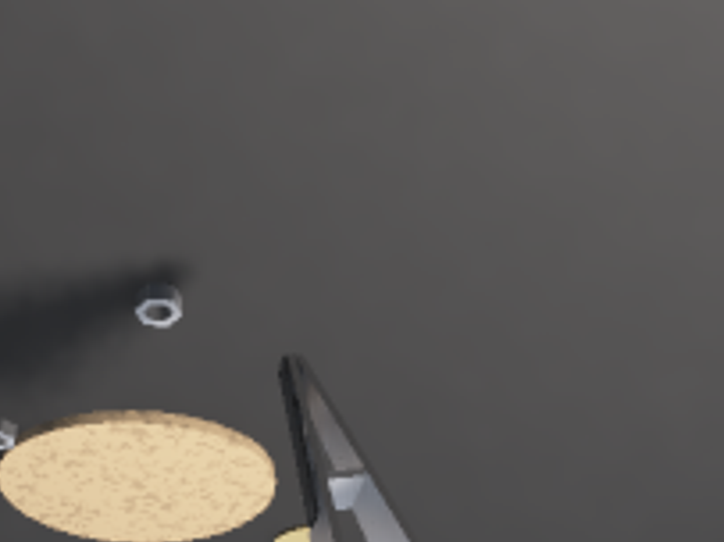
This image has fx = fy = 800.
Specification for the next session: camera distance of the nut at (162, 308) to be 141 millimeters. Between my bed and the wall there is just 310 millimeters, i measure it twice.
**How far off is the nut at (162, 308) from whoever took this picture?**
Its depth is about 185 millimeters.

